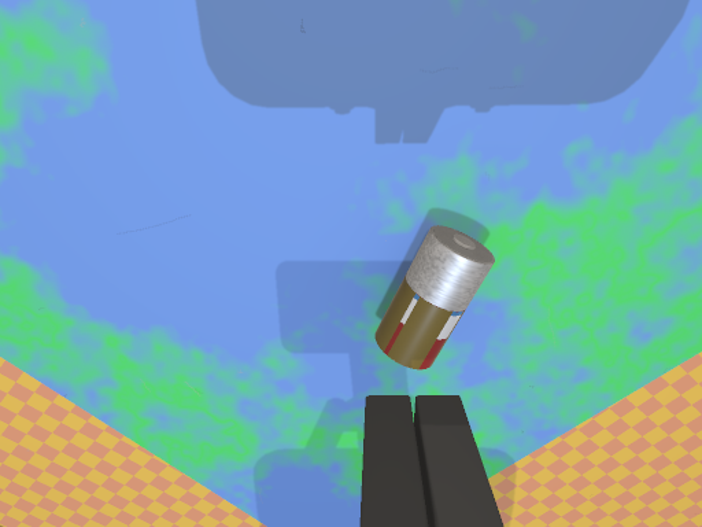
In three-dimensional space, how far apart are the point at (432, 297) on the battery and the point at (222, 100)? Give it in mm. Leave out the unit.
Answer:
99
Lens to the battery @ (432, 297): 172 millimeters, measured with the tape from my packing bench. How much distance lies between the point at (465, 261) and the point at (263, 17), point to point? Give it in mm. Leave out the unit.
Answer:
98
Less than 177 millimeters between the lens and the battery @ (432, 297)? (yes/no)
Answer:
yes
